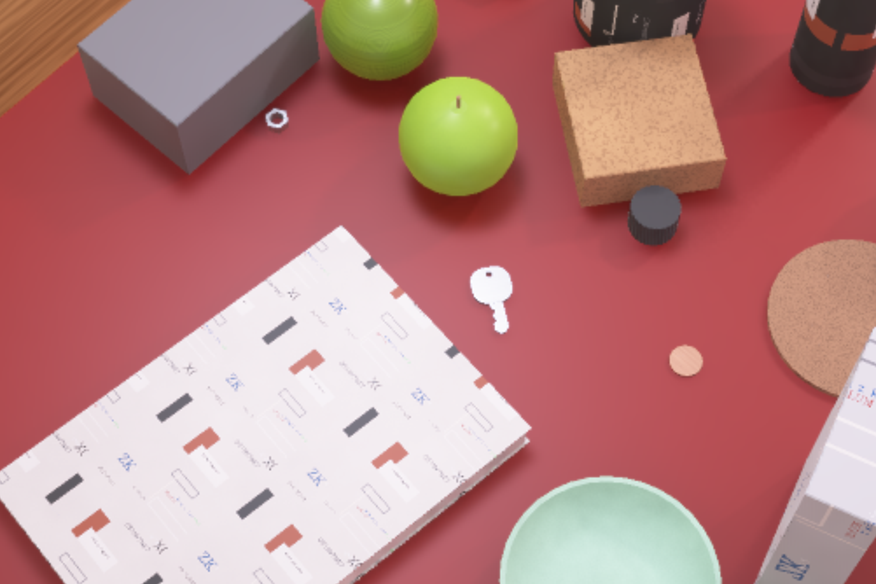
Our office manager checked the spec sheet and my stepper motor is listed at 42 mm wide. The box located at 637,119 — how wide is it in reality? 89 mm.
